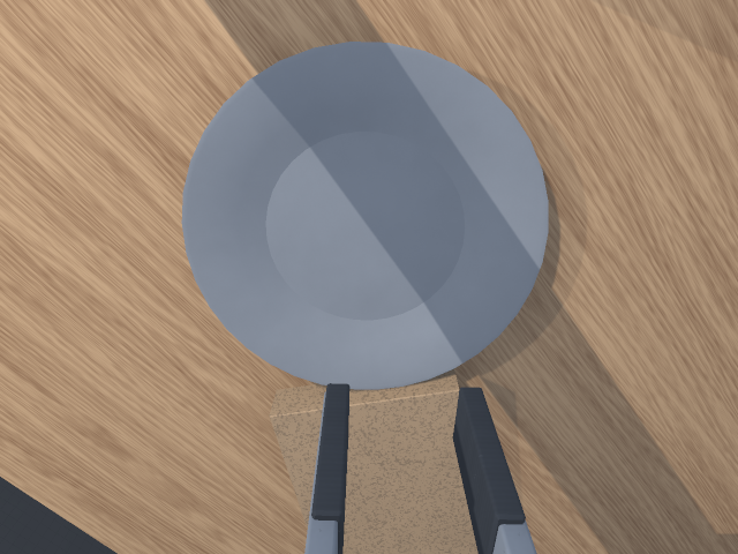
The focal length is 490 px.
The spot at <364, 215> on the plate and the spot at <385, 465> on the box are 7.6 inches apart.
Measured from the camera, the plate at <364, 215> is 12.4 inches away.
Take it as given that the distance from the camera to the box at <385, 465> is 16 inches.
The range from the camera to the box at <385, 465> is 16 inches.
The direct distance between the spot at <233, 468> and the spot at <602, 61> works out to 17.4 inches.
